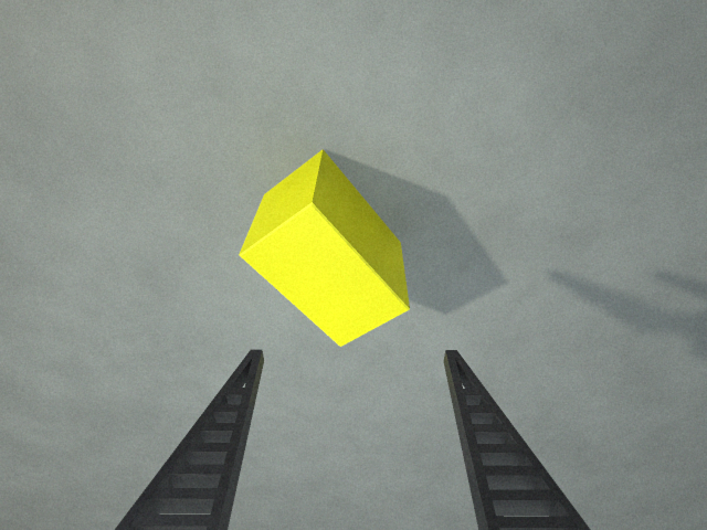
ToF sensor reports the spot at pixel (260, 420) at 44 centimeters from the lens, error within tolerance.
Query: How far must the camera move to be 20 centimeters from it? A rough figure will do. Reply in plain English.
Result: Going by the figure you gave, it's 24 centimeters.
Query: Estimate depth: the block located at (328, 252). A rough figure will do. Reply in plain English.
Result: Seen from the camera, the block located at (328, 252) lies at a depth of 23 centimeters.
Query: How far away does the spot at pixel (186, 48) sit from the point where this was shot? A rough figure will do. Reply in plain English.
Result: The depth at the spot at pixel (186, 48) is 24 centimeters.
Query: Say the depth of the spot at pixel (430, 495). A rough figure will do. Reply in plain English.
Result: Relative to the camera, the spot at pixel (430, 495) sits at a depth of 52 centimeters.
